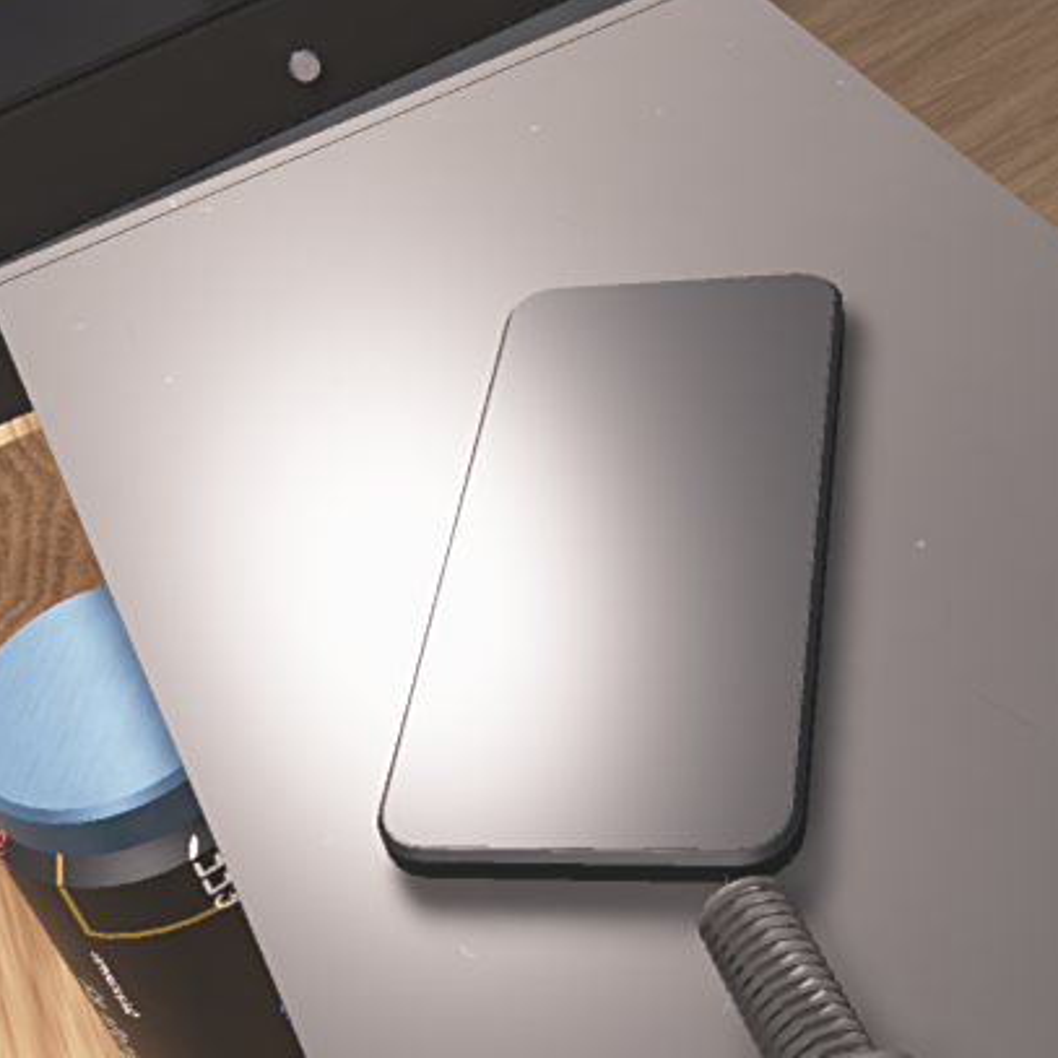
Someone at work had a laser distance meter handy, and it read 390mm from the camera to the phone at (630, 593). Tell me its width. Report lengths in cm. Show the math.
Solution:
Distance ≈ 39.0 cm (as stated)
Edges: (444, 562), (822, 591)
Span in pixels = sqrt((822 - 444)^2 + (591 - 562)^2) = 379 px
Focal length ≈ 2030 px
Real span = distance * span in pixels / focal length = 39.0 * 379 / 2030 = 7.3 cm
